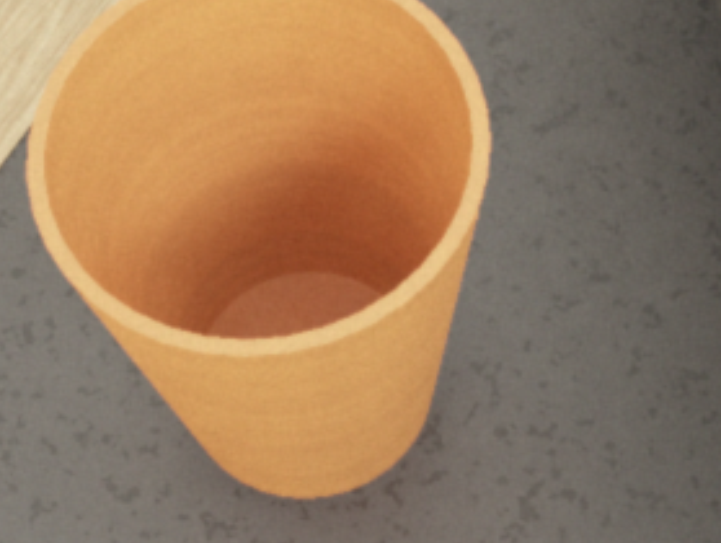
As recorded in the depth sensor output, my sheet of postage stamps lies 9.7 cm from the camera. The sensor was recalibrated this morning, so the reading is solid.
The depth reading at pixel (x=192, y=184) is 38.4 cm.
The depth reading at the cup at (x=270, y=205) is 40.3 cm.
